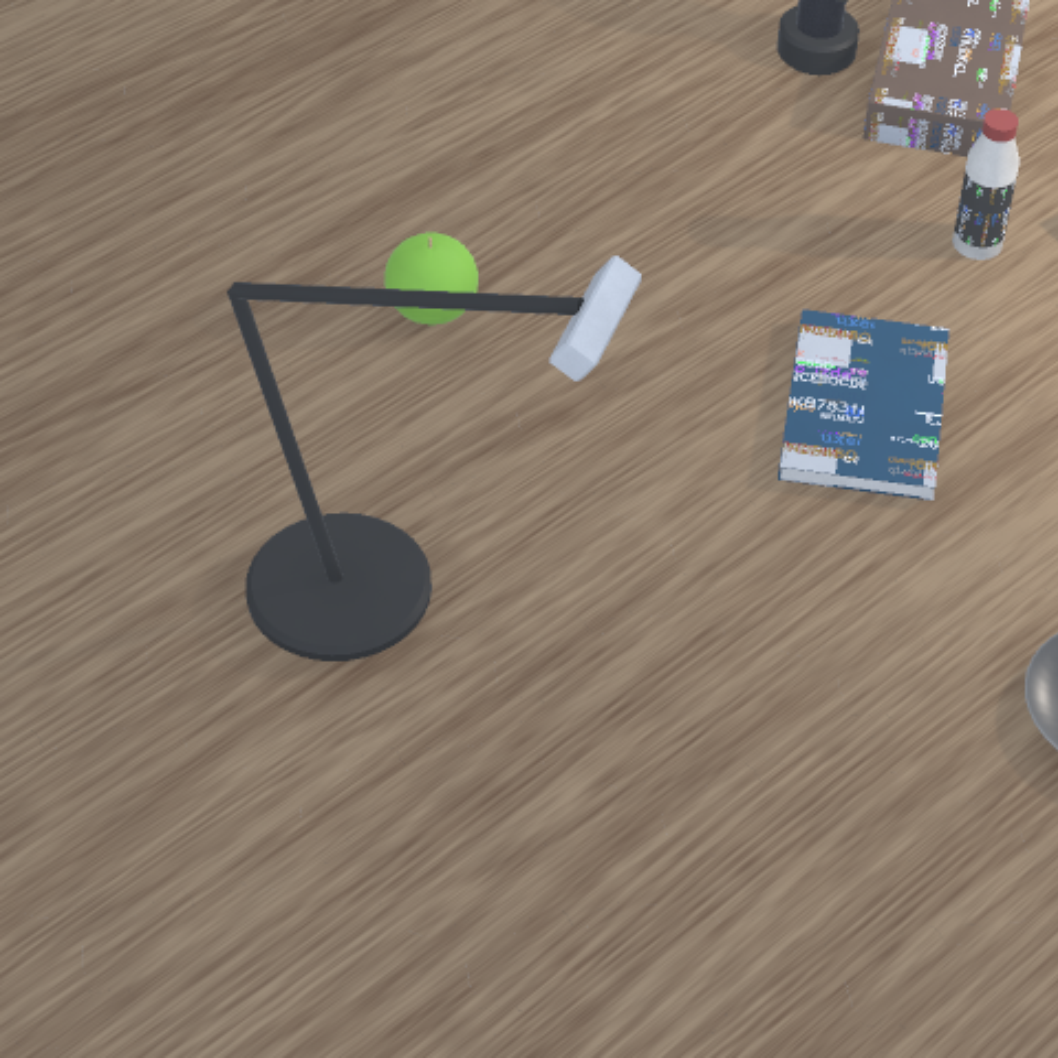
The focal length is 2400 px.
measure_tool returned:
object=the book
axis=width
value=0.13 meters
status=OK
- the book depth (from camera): 2.05 meters
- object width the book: 0.13 meters
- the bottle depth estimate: 2.14 meters
